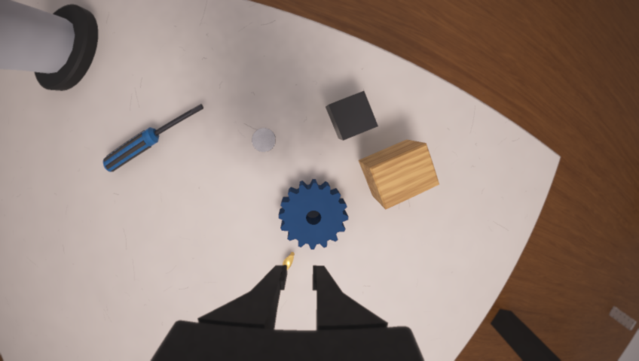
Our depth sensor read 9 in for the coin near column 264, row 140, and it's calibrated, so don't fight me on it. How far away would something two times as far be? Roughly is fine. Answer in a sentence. Going by the figure you gave, it's 18 in.
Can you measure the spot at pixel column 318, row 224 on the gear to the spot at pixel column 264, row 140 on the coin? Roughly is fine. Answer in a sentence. In the real scene, the spot at pixel column 318, row 224 on the gear and the spot at pixel column 264, row 140 on the coin are separated by 3 in, point to point.
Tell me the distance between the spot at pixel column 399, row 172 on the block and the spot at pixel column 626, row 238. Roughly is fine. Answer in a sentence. The segment joining the spot at pixel column 399, row 172 on the block and the spot at pixel column 626, row 238 has a length of 97 in.
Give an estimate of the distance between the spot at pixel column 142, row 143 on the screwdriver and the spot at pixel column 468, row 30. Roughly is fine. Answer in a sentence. The spot at pixel column 142, row 143 on the screwdriver and the spot at pixel column 468, row 30 are 45 in apart.
